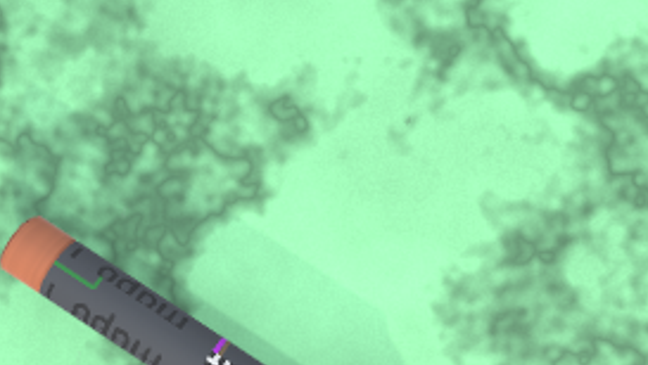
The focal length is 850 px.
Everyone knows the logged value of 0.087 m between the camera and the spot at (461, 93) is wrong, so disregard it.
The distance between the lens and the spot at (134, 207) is 0.231 m.
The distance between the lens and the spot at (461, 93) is 0.231 m.
